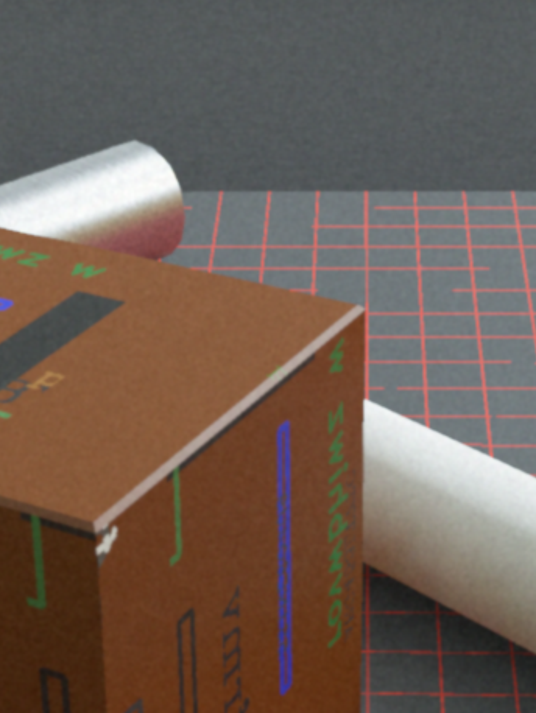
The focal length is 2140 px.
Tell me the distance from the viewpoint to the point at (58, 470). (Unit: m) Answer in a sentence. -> Along the camera's viewing axis, the point at (58, 470) is 0.254 metres out.
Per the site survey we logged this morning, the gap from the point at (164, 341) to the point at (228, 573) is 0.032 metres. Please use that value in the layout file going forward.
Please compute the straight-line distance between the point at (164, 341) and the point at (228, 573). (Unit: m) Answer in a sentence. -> From the point at (164, 341) to the point at (228, 573) it is 0.032 metres.
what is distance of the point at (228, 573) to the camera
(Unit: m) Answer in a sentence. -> The camera is separated from the point at (228, 573) by 0.269 metres.
